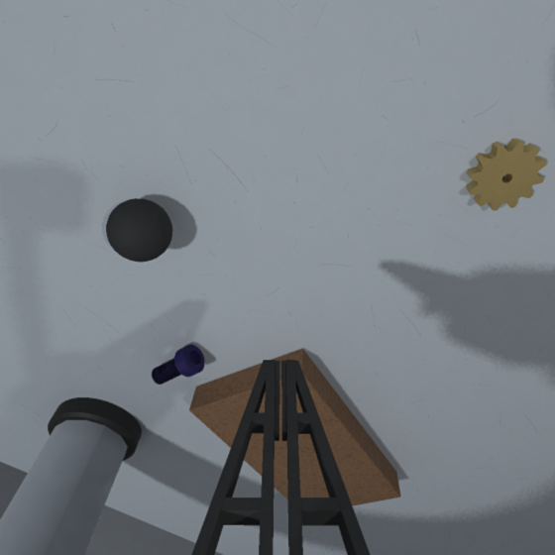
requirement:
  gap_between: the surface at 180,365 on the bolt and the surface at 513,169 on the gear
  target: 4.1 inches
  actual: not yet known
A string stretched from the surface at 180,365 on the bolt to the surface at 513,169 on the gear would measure 10.5 inches.
